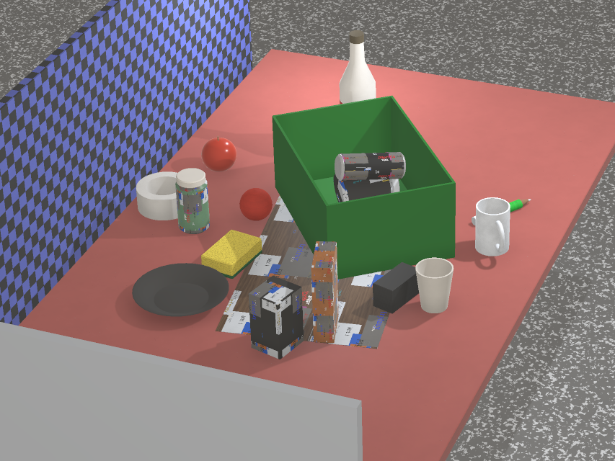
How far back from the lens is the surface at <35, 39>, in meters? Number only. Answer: 6.51
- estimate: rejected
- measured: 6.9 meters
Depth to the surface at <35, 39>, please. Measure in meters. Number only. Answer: 6.9
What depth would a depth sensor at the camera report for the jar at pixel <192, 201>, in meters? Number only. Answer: 4.24
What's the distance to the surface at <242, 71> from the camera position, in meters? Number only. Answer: 5.04
